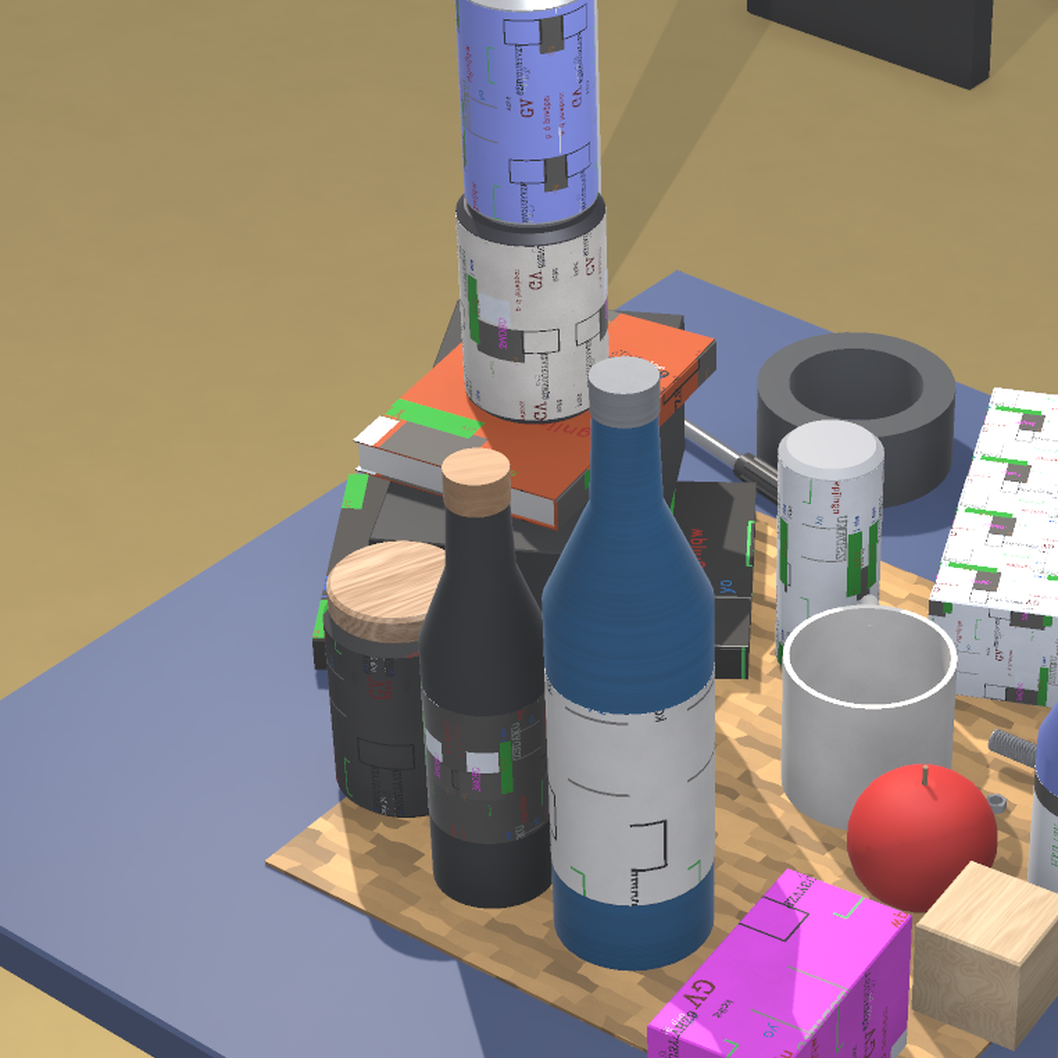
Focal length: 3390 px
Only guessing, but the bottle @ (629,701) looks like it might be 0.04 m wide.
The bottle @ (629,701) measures 0.07 m across.
